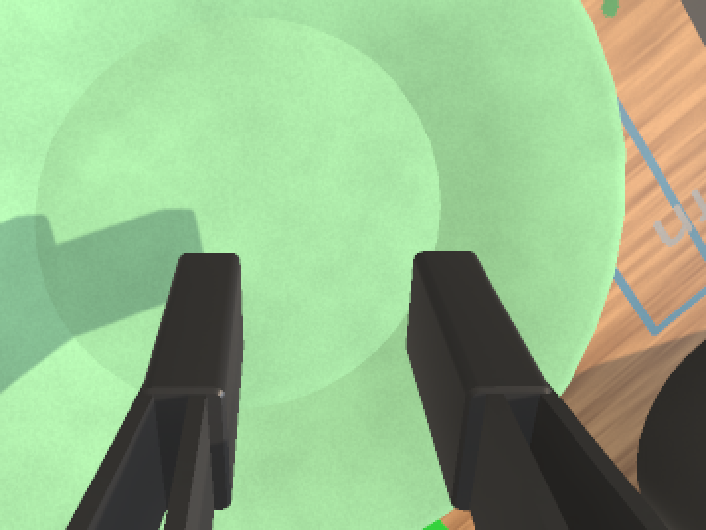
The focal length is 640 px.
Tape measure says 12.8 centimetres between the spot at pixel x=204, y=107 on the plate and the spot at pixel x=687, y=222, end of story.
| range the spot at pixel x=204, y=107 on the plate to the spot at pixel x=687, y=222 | 12.8 centimetres |
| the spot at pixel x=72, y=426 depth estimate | 13.5 centimetres |
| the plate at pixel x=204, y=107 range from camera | 12.5 centimetres |
